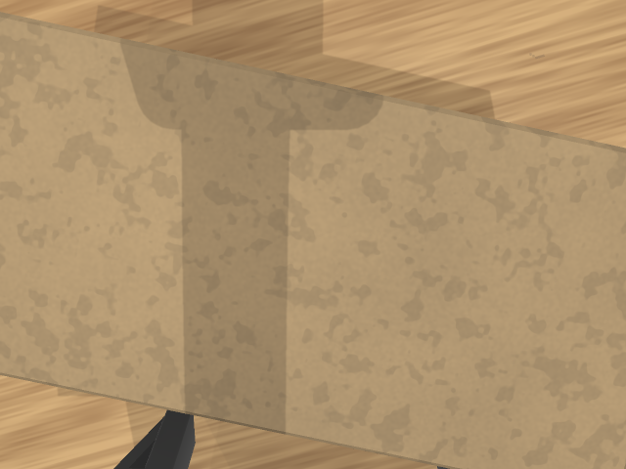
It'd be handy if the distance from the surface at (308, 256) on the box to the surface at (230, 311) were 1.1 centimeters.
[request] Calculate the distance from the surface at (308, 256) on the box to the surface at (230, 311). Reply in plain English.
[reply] As the crow flies, the surface at (308, 256) on the box to the surface at (230, 311) is 1.4 centimeters.
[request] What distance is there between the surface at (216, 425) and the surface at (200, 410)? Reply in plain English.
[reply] The Euclidean distance from the surface at (216, 425) to the surface at (200, 410) measures 11.3 centimeters.
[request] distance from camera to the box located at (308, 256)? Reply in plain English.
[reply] In camera coordinates, the box located at (308, 256) has a depth of 8.4 centimeters.
